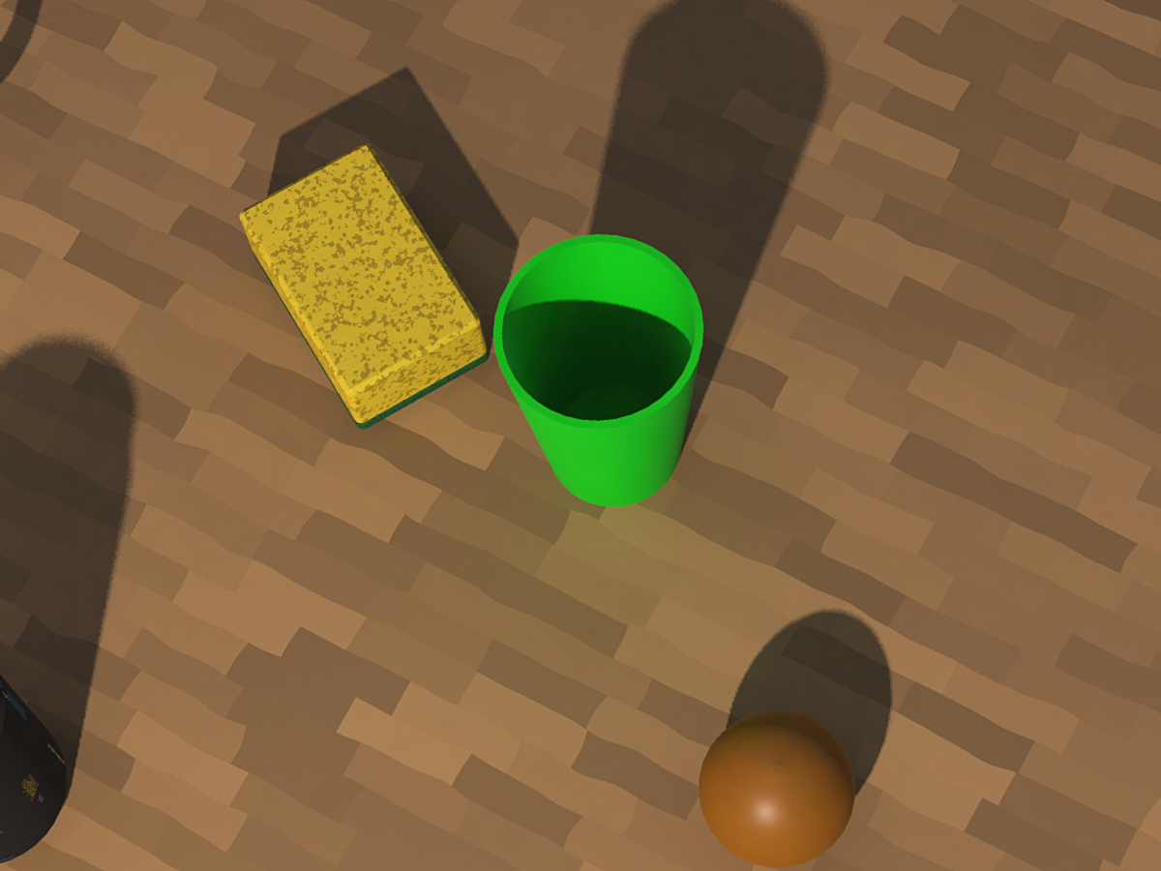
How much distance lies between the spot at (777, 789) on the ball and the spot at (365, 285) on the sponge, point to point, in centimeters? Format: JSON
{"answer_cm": 25.6}
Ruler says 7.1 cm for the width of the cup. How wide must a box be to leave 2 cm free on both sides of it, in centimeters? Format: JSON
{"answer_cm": 11.1}
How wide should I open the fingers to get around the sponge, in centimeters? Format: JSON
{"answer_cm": 6.1}
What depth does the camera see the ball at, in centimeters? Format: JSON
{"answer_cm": 107.7}
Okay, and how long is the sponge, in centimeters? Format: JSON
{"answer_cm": 9.8}
